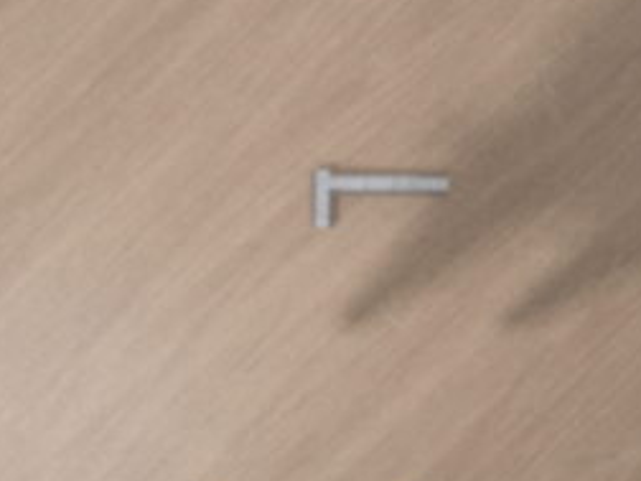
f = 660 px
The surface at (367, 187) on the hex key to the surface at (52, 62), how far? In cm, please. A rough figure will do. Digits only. 11
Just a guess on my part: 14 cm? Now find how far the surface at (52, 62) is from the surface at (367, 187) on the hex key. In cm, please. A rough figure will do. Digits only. 11
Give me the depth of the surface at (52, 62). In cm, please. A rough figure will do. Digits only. 21
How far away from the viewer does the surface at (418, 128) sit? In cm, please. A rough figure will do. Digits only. 22
